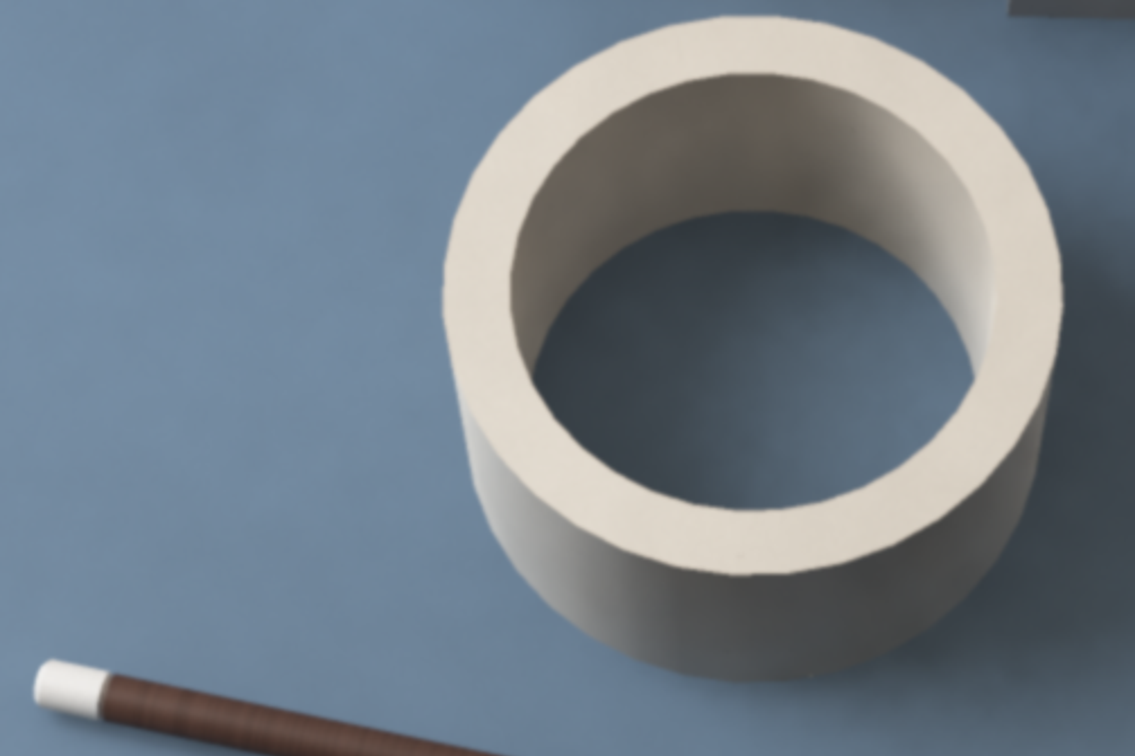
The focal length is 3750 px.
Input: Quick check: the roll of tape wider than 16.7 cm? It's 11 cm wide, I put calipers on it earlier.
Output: No
